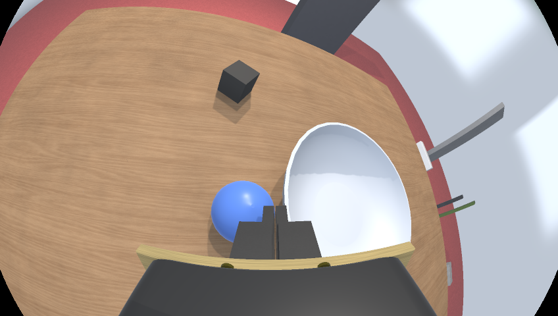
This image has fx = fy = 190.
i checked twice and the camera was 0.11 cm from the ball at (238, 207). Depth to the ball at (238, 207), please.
That 0.11 cm doesn't fit this picture. I'd estimate 0.11 m.
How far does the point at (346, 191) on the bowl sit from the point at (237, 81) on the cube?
~0.176 m.
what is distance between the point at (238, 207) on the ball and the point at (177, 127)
~0.106 m.
